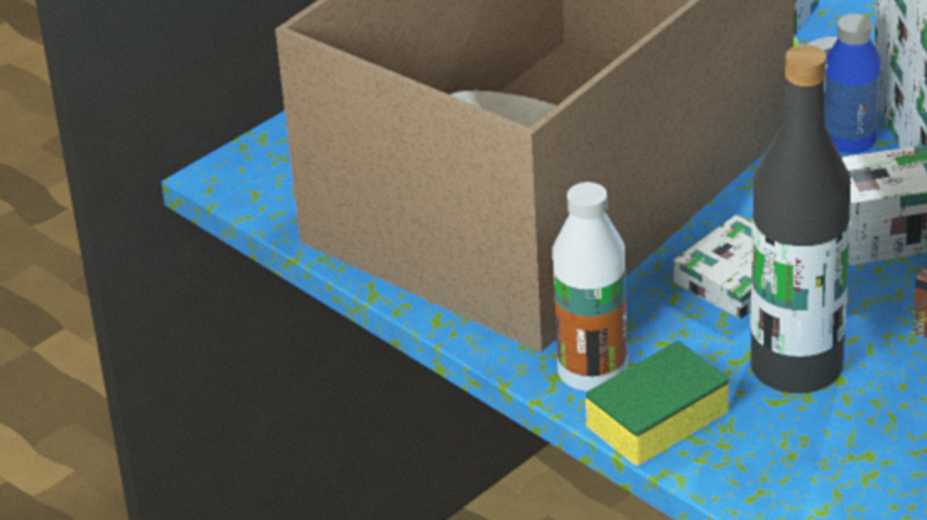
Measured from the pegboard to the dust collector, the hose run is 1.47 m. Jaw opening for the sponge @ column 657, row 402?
0.07 m
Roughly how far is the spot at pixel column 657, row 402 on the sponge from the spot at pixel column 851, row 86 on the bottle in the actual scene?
0.41 m
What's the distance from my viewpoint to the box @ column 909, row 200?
2.19 m
